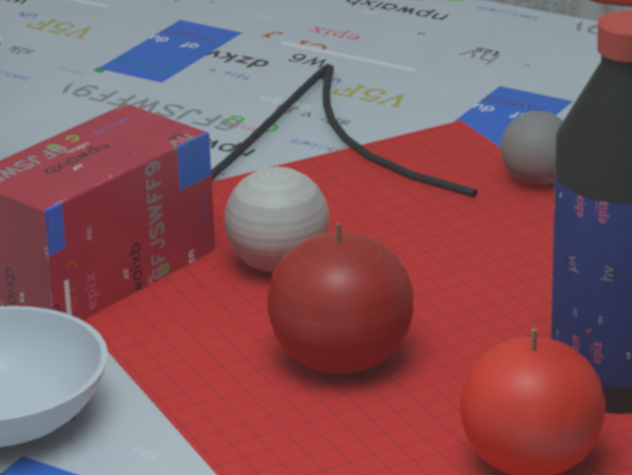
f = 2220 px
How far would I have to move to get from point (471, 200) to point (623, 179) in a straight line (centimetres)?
27cm
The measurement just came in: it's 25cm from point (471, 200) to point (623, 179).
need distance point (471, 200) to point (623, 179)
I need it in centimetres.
25cm
